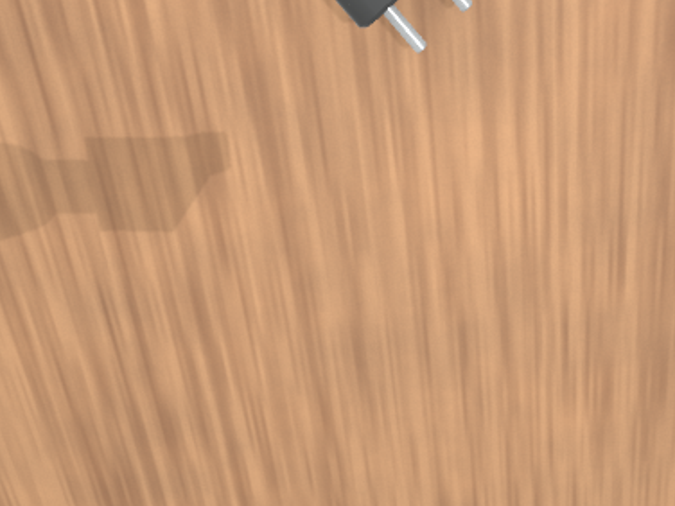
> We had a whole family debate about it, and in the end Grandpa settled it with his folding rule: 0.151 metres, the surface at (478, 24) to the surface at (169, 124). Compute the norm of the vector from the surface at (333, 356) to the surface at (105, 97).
0.175 metres
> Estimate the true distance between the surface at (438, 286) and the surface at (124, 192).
0.165 metres
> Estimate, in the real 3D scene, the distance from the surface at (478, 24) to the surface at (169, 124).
0.151 metres
